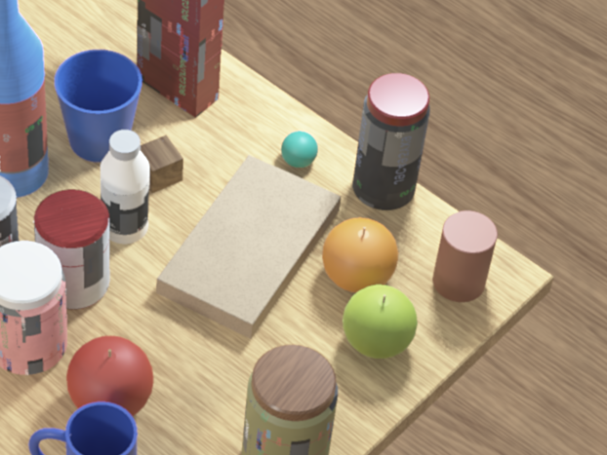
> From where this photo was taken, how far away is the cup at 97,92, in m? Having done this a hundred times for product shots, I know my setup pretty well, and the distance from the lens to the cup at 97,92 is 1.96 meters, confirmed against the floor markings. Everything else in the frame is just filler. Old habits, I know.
1.96 meters
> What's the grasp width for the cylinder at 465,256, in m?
~0.05 meters
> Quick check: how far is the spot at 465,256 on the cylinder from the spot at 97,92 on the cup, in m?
~0.42 meters
